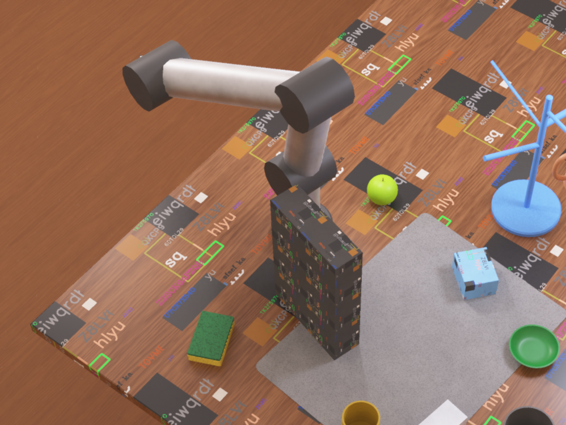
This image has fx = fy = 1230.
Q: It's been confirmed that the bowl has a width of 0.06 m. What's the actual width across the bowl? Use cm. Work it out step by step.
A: Actual size = 6.0 cm (given)
Answer: 6.0 cm
